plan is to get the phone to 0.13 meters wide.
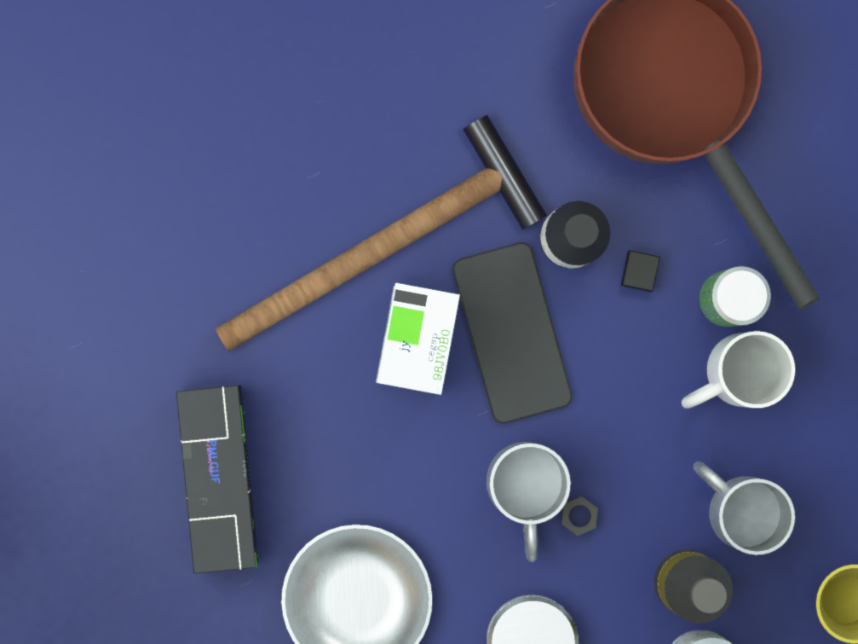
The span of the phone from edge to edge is 0.08 meters.
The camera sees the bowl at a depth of 3.53 meters.
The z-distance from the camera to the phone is 3.53 meters.
